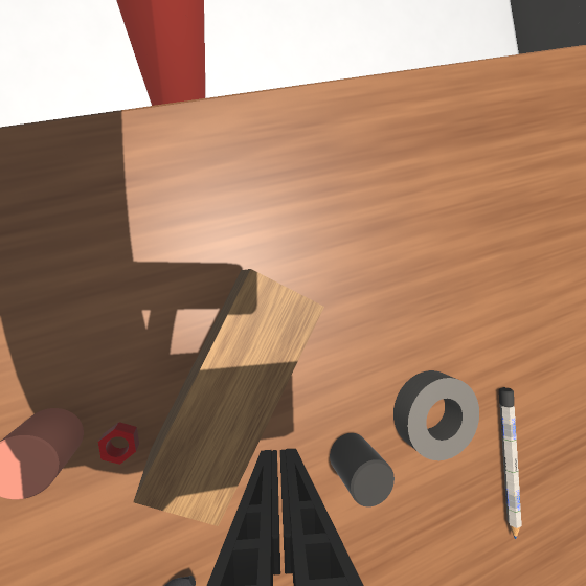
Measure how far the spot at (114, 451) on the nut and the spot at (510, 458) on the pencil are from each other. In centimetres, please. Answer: Straight-line distance, the spot at (114, 451) on the nut to the spot at (510, 458) on the pencil: 30.6 centimetres.
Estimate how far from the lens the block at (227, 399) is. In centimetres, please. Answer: The camera sees the block at (227, 399) at a depth of 16.7 centimetres.
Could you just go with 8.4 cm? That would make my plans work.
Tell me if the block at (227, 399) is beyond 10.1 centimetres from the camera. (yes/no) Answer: Yes
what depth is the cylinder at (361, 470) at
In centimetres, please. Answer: Along the camera's viewing axis, the cylinder at (361, 470) is 20.3 centimetres out.
